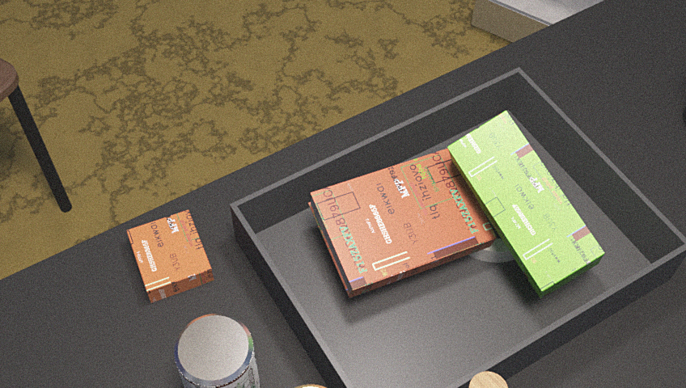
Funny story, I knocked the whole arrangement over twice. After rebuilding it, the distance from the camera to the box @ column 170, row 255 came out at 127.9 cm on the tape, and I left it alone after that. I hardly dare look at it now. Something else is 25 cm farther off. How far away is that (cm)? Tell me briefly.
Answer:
That comes to 152.9 cm.
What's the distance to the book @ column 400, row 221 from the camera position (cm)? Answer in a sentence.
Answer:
The range from the camera to the book @ column 400, row 221 is 125.5 cm.
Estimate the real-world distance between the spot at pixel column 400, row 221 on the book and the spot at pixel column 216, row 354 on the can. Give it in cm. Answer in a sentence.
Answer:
The straight-line distance between the spot at pixel column 400, row 221 on the book and the spot at pixel column 216, row 354 on the can is 34.4 cm.
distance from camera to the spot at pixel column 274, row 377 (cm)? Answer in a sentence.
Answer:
In camera coordinates, the spot at pixel column 274, row 377 has a depth of 121.1 cm.
